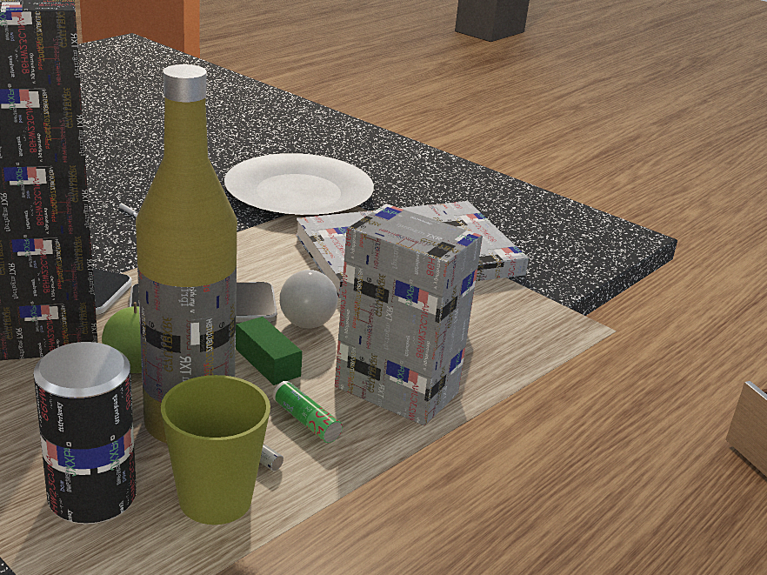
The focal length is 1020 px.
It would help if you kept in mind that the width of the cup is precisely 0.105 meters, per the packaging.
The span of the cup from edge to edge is 0.105 meters.
